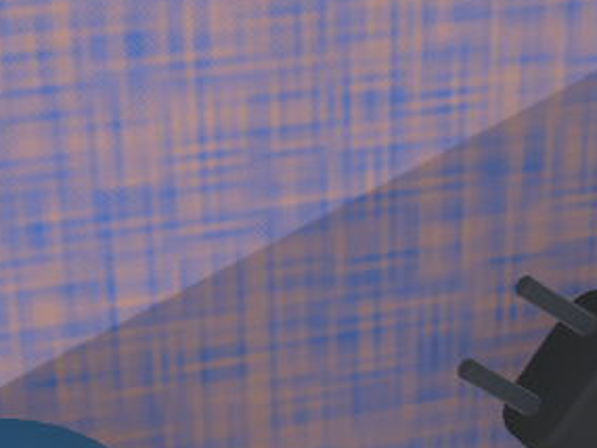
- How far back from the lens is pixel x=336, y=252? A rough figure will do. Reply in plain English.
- Pixel x=336, y=252 sits about 29cm away.
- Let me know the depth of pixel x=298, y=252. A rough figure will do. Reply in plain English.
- Approximately 28cm.
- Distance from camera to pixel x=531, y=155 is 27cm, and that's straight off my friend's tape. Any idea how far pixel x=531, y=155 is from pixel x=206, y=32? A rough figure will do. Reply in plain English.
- It comes to 6cm.
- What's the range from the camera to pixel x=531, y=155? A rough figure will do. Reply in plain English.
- No need to estimate: it's 27cm.
